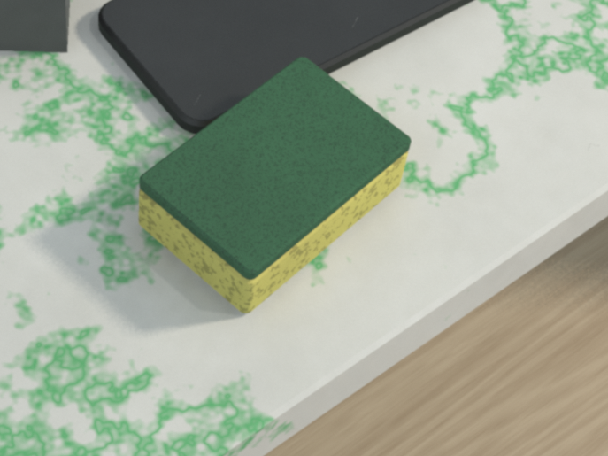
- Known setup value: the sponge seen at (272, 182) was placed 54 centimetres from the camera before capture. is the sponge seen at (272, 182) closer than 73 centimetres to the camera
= Yes.
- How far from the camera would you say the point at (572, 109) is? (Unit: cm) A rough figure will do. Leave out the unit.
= 61
